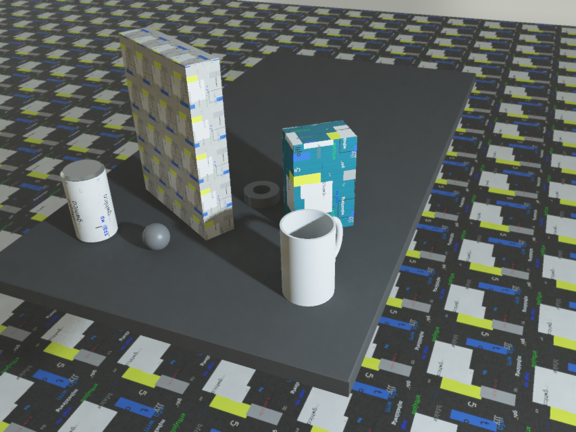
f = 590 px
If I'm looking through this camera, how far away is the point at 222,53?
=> About 4.203 m
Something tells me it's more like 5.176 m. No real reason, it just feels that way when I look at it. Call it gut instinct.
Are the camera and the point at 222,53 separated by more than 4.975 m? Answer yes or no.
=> No
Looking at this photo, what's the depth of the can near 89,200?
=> About 0.912 m
